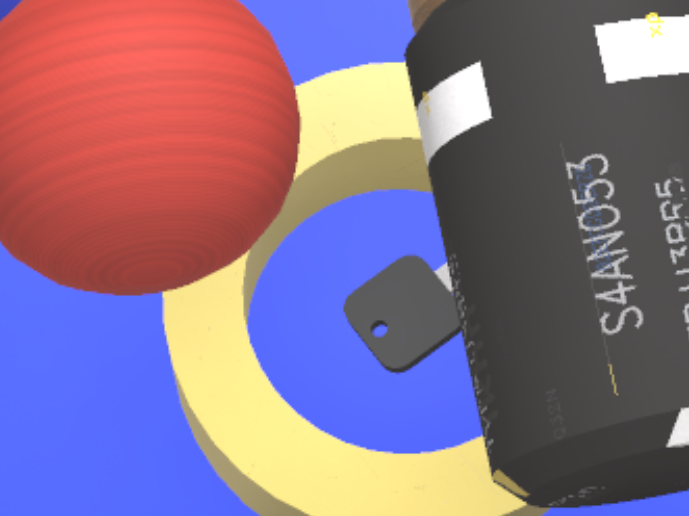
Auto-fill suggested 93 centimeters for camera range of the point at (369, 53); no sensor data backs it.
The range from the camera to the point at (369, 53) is 78.1 centimeters.
